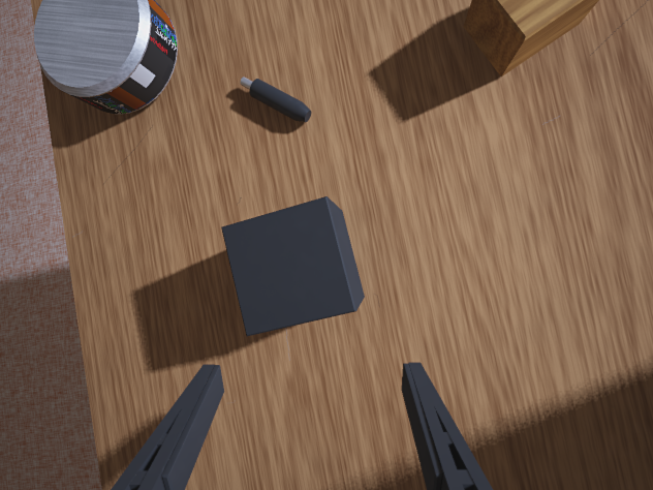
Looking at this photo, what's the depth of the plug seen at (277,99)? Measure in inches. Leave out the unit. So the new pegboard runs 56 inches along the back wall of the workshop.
8
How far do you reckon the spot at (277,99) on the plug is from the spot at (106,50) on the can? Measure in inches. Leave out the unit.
4
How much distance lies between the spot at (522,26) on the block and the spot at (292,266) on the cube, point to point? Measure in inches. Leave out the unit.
6
